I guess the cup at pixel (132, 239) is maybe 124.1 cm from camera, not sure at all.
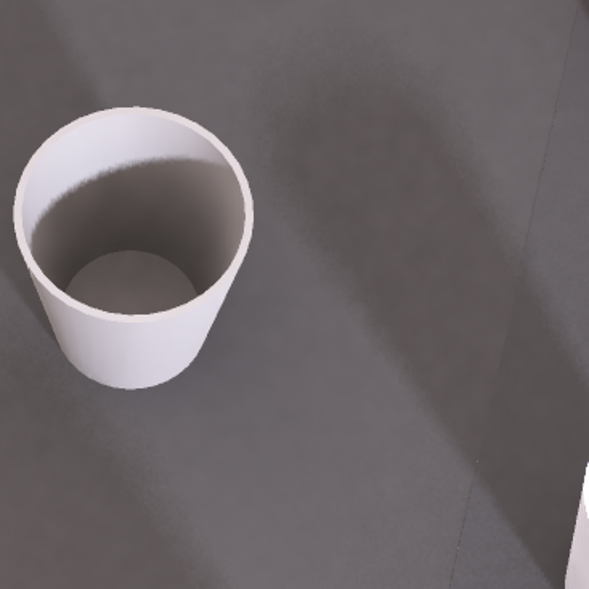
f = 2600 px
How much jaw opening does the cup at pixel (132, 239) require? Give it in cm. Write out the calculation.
Depth: about 95.0 cm
Endpoints: (16, 190), (226, 290)
Size in the image = sqrt((226 - 16)^2 + (290 - 190)^2) = 233 px
Actual size = depth * size in the image / focal length = 95.0 * 233 / 2600 = 8.5 cm
